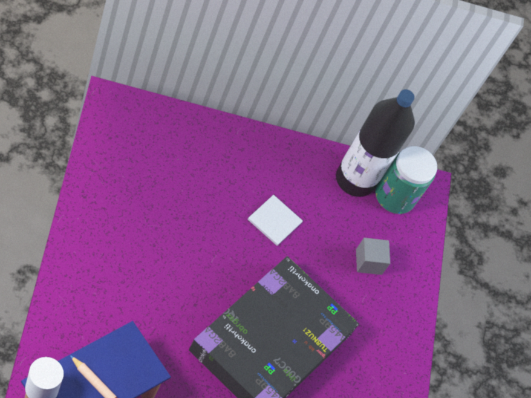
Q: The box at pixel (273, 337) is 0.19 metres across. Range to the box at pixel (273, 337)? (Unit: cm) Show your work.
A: Real span ≈ 19.0 cm (given)
Edge pixels: (238, 300), (310, 374)
Apparent span = √((310 − 238)² + (374 − 300)²) = 103 px
Focal length ≈ 1340 px
Depth = focal length × real span ÷ apparent span = 1340 × 19.0 ÷ 103 = 247.2 cm
